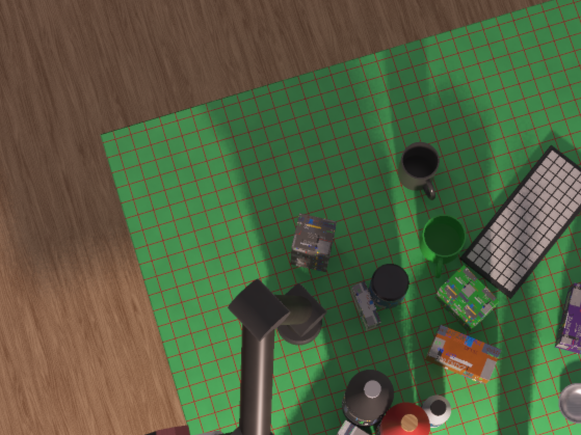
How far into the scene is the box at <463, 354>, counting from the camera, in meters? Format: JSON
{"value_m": 3.44}
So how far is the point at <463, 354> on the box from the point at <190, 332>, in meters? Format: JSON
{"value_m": 0.54}
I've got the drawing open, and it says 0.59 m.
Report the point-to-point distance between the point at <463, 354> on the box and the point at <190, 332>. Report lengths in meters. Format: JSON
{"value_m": 0.59}
